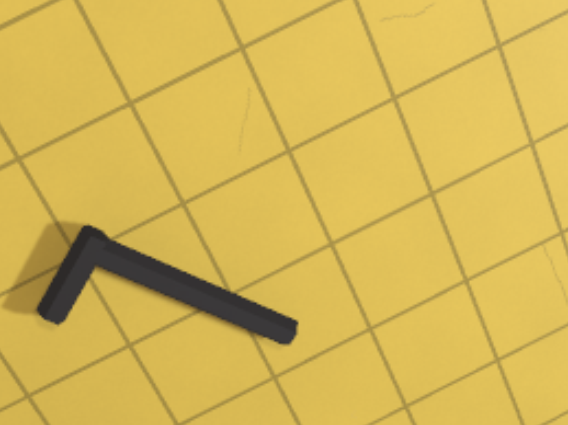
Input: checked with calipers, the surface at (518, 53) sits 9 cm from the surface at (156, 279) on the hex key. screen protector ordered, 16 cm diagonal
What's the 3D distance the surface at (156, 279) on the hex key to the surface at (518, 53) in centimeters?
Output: 9 centimetres
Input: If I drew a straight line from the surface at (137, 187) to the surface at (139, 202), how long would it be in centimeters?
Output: ~0.3 centimetres
